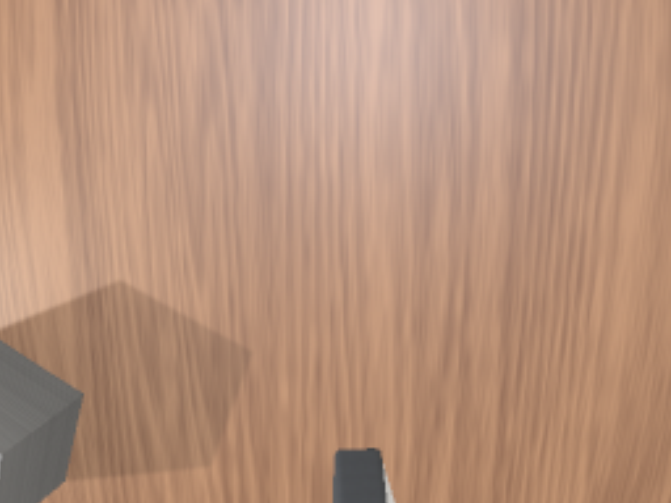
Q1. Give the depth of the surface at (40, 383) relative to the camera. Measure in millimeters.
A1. That's 187 mm.

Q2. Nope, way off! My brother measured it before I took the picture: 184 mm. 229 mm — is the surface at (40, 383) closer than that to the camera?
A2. yep

